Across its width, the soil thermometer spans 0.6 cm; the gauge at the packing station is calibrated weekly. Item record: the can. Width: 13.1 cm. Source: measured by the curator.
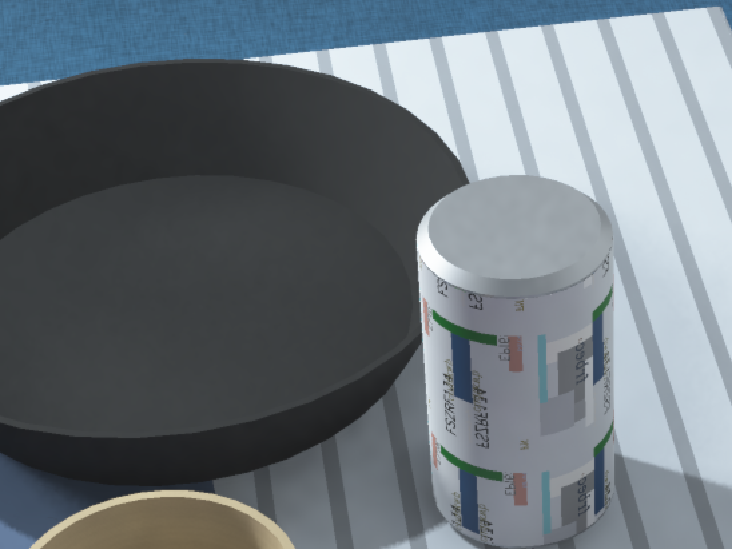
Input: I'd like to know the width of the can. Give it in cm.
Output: That's given as 13.1 centimetres.
